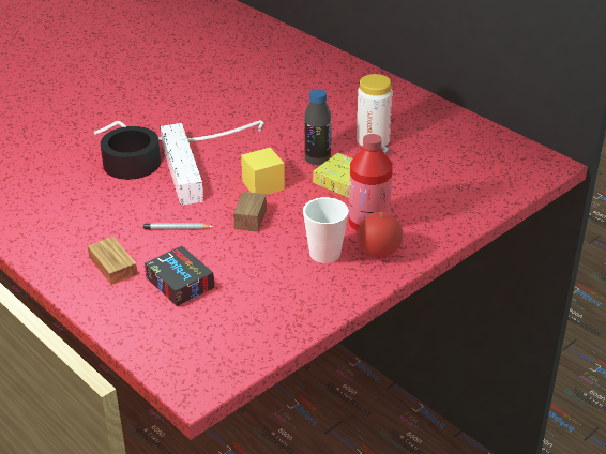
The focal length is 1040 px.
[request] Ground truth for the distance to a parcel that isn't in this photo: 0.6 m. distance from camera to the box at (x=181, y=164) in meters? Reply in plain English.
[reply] Its depth is about 1.81 m.
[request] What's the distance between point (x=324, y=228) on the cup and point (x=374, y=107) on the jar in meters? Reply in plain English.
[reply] ~0.35 m
